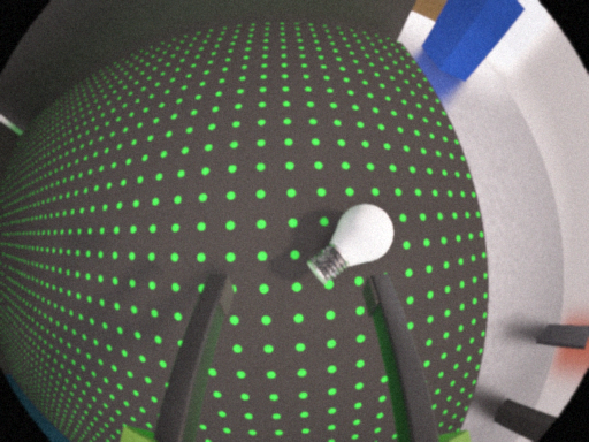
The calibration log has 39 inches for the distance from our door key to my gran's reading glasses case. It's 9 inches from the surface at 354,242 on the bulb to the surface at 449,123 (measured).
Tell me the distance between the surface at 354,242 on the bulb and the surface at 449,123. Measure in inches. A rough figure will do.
A string stretched from the surface at 354,242 on the bulb to the surface at 449,123 would measure 9 inches.

